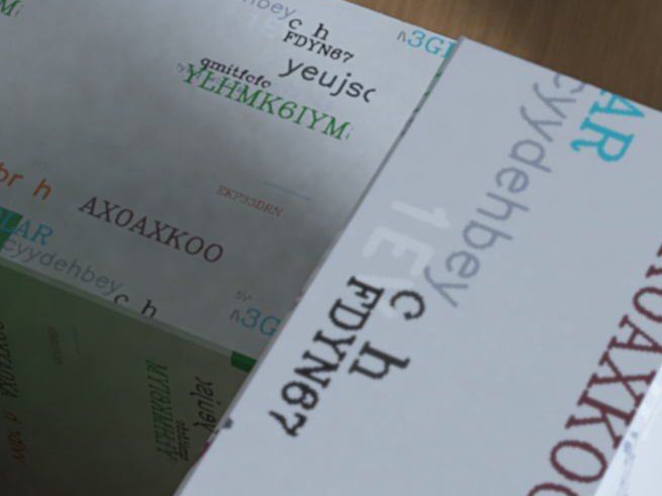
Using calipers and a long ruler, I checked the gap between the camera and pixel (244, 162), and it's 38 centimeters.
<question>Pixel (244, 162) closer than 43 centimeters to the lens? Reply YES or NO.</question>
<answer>YES</answer>
